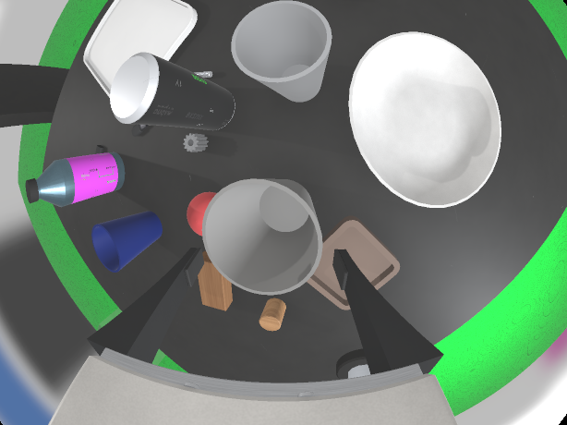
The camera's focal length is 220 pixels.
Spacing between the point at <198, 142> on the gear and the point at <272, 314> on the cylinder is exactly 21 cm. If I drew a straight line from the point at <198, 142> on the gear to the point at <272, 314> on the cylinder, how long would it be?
21 cm

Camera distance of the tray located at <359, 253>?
22.7 cm

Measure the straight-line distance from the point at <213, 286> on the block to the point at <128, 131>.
25 cm

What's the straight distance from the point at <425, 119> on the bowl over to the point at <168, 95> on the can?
22.5 cm

